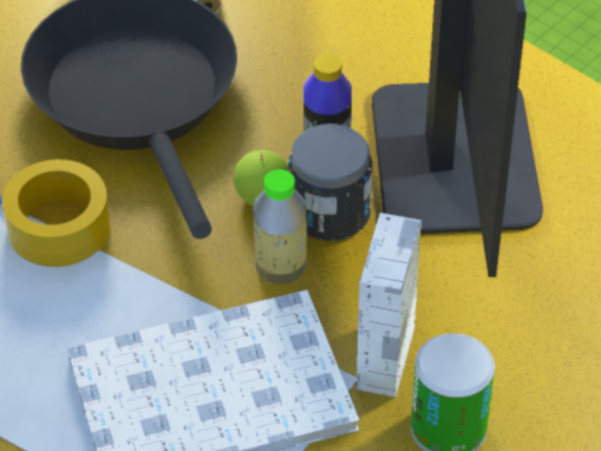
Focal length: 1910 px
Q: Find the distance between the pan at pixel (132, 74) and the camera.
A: 2.17m.
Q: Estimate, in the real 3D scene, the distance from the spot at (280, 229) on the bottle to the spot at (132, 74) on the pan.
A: 0.36m.
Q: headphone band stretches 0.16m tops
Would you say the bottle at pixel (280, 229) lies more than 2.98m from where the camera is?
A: No.
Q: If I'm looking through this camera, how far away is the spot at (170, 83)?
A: 2.16m.
